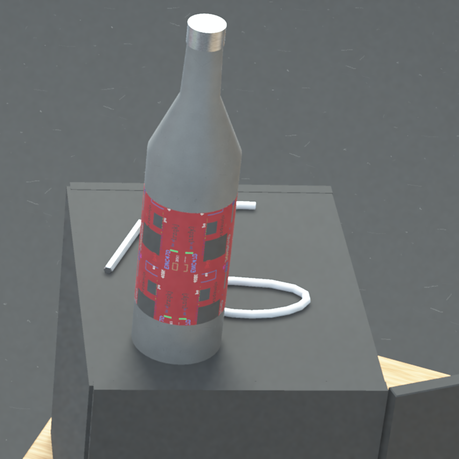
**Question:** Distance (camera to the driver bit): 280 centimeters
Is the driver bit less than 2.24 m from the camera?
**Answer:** No.

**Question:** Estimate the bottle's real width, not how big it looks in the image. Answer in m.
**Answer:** 0.1 m.

